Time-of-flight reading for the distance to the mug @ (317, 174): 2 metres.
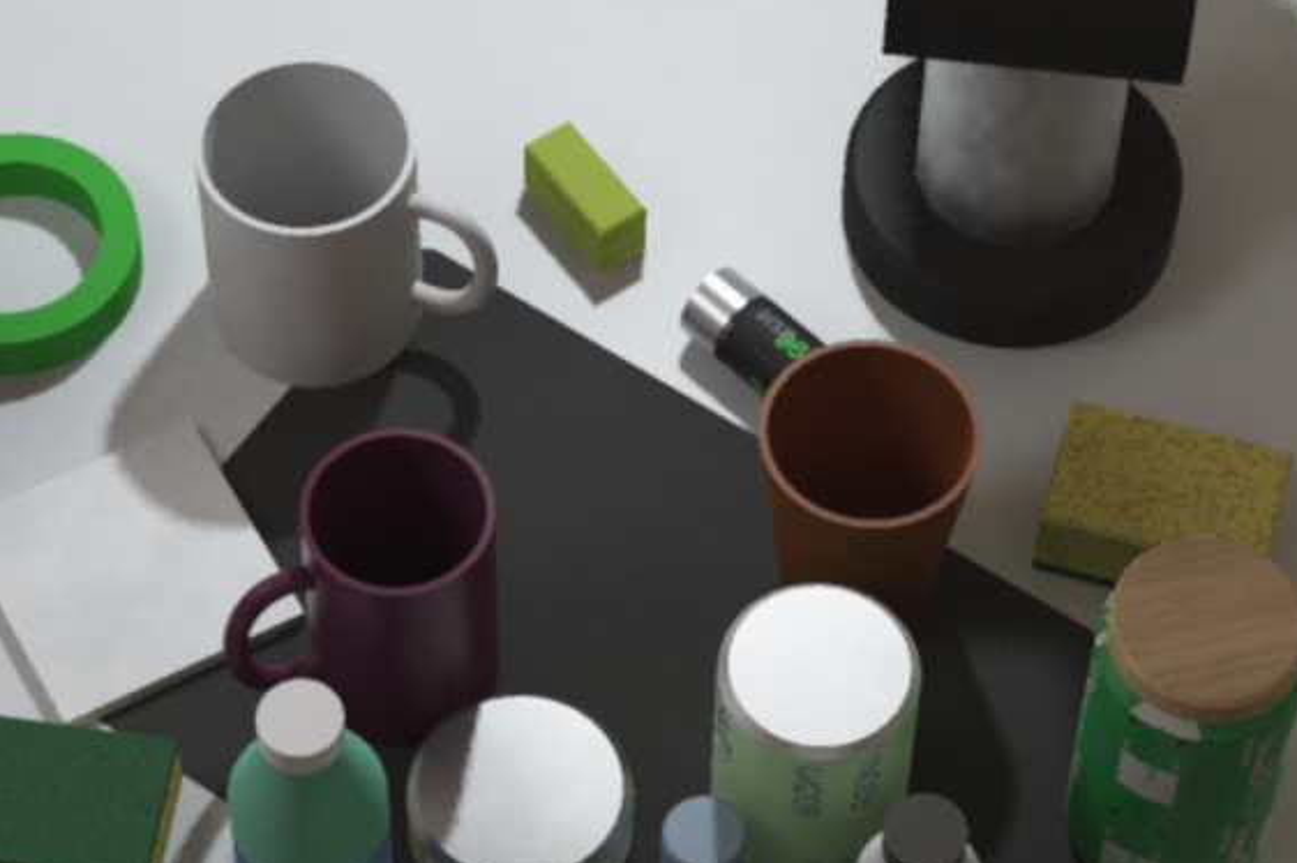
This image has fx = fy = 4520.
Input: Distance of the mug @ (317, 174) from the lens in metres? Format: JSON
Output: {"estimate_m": 2}
